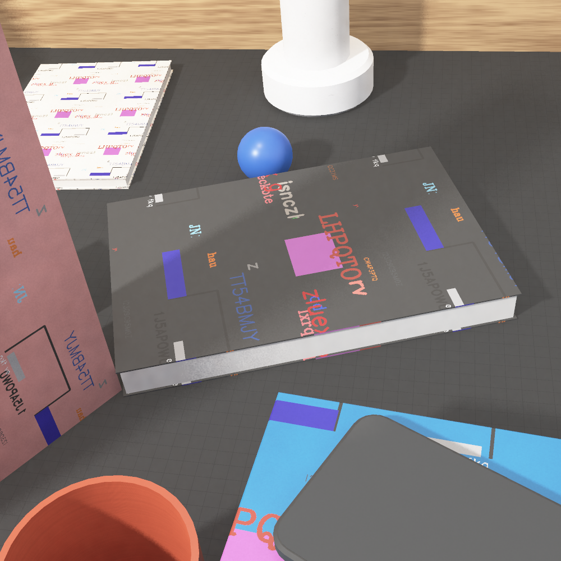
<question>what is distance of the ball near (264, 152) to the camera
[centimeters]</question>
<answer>59.1</answer>
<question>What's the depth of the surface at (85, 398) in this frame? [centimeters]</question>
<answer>45.5</answer>
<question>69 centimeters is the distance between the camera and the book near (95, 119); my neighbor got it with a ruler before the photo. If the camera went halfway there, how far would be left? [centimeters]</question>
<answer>34.5</answer>
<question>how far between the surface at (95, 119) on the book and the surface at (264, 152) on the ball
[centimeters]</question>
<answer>18.6</answer>
